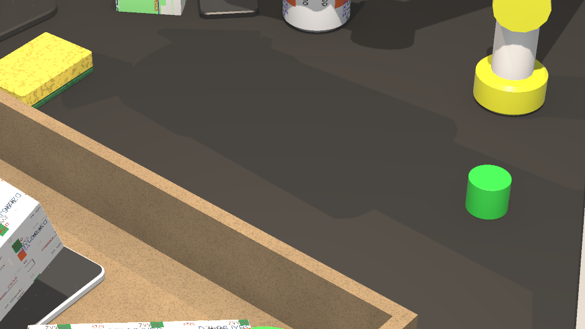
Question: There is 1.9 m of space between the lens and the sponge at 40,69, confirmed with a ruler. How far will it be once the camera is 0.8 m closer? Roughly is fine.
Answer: 1.1 m.

